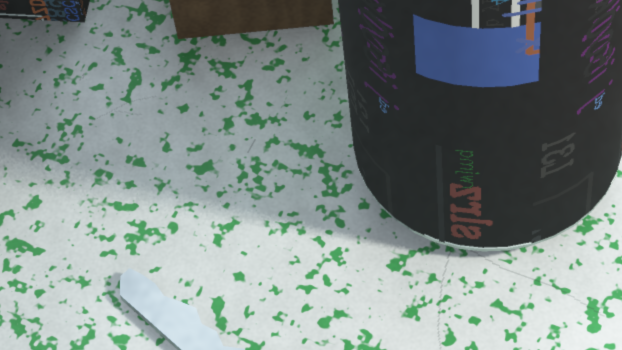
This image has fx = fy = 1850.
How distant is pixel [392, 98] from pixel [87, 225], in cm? 7.8
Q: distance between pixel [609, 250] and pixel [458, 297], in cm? 3.1
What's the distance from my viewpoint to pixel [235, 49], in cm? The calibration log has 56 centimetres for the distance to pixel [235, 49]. 56
